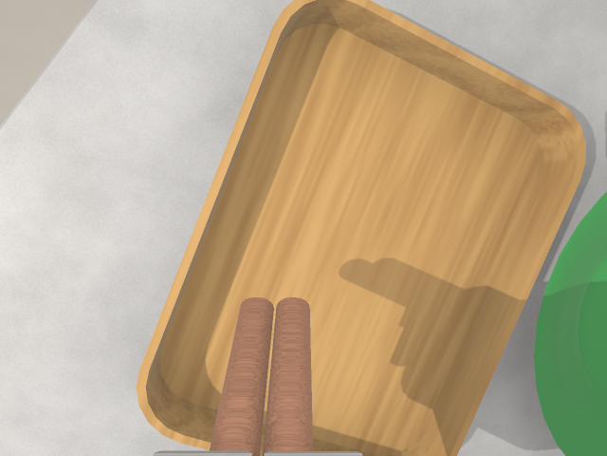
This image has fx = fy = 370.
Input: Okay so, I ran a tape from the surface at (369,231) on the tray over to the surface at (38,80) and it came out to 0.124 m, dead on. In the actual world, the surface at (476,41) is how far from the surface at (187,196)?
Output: 0.123 m.
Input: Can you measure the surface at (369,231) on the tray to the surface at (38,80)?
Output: 0.124 m.
